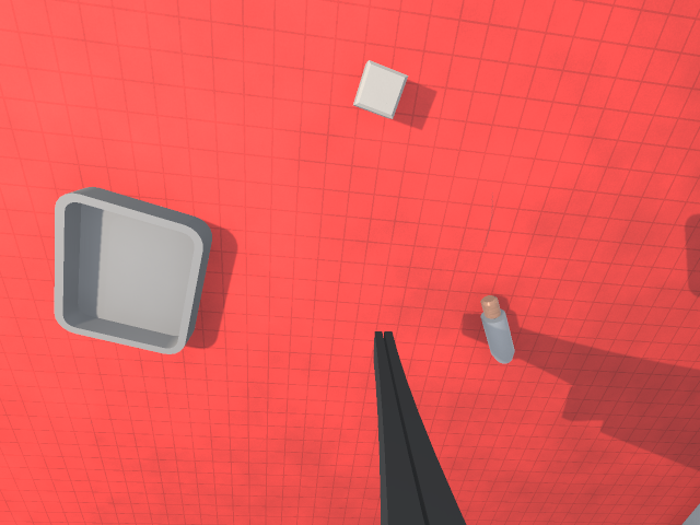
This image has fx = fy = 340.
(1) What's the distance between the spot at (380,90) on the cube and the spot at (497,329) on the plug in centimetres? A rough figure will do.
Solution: 16
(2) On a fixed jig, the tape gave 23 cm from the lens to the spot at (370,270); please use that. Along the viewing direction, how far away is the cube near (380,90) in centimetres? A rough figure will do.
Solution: 17
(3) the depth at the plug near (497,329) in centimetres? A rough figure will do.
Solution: 23
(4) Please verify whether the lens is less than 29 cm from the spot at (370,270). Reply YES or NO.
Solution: YES
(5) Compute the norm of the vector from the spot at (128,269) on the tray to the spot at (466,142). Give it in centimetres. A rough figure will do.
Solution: 22
